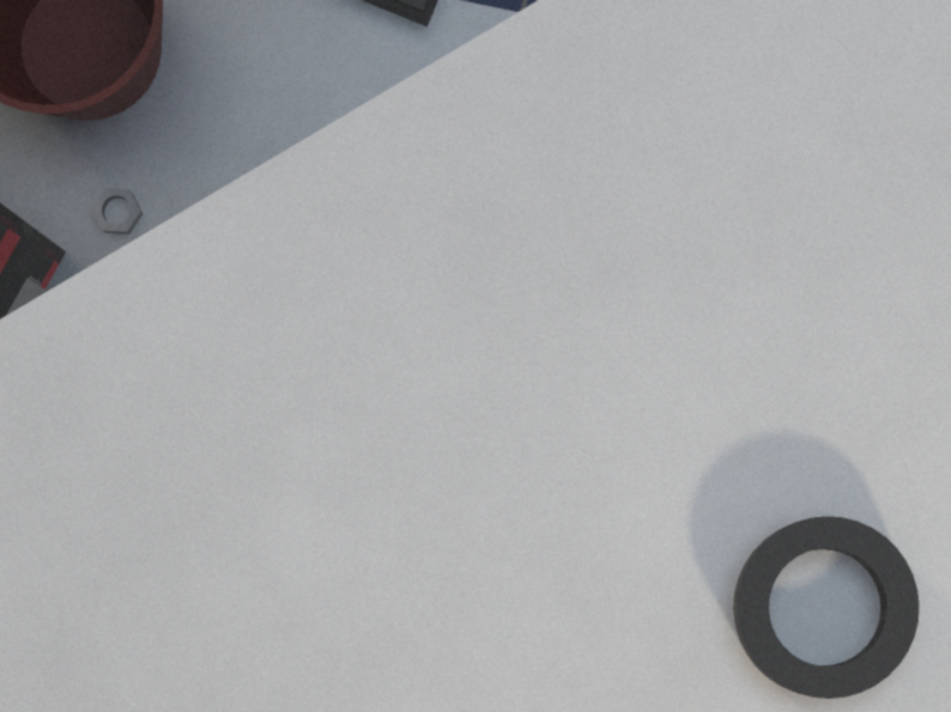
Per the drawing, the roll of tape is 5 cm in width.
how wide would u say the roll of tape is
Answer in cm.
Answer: 5 cm.
